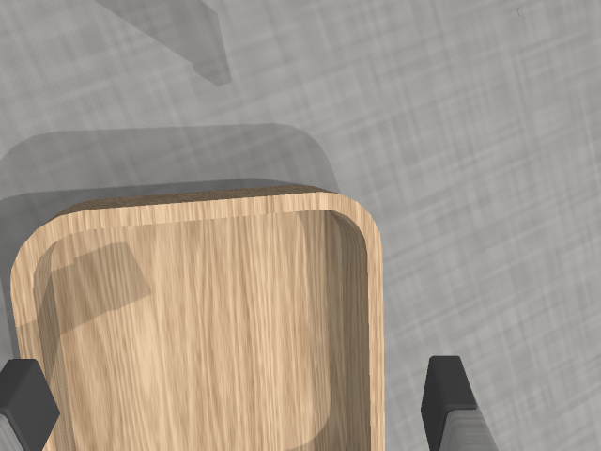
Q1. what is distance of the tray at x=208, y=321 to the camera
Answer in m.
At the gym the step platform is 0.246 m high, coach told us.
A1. 0.217

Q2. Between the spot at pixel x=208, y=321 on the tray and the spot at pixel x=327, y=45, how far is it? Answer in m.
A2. 0.132

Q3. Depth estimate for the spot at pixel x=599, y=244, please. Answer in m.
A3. 0.276

